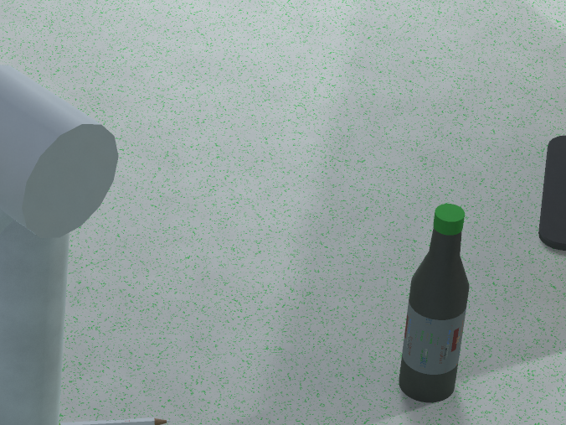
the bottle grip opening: 6cm
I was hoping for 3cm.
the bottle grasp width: 6cm
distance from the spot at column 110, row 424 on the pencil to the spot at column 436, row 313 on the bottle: 35cm
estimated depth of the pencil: 232cm
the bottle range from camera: 229cm
